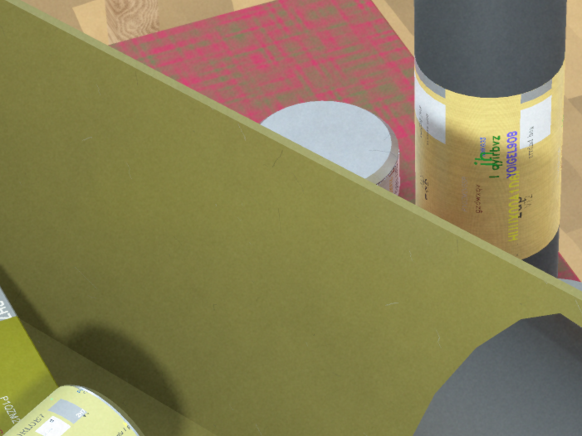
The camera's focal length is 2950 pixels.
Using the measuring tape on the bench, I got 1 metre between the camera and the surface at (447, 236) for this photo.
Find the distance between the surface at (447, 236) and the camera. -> 1 metre
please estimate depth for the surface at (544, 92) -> 1.15 metres
